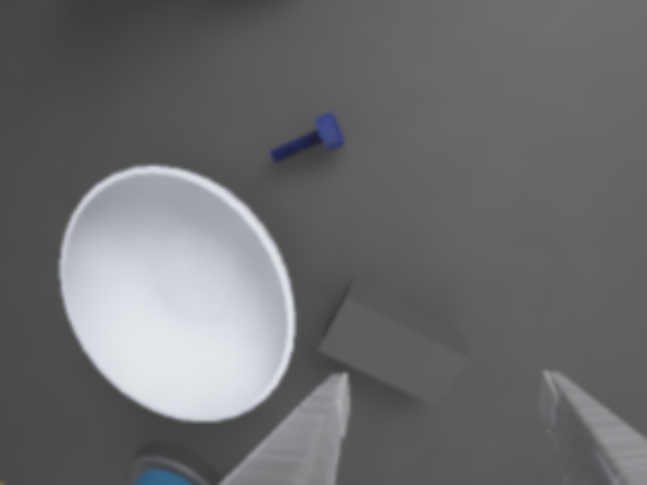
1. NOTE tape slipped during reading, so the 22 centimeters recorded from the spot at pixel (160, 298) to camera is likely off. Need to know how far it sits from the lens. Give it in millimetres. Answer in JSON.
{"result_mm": 285}
